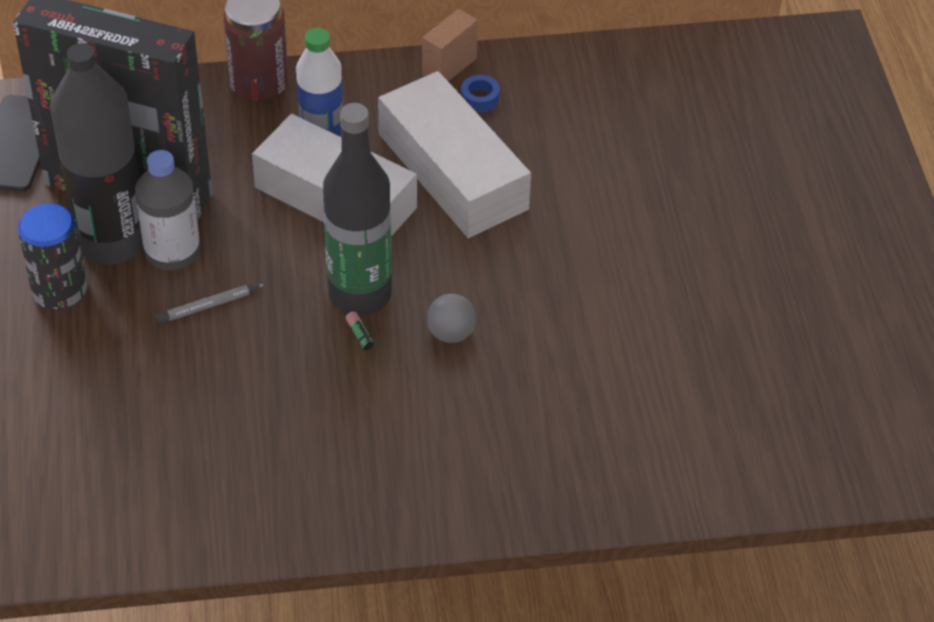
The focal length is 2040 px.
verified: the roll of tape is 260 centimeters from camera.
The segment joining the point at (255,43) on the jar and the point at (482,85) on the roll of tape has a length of 30 centimeters.
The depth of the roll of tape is 260 centimeters.
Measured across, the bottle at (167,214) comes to 7 centimeters.
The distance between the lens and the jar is 252 centimeters.
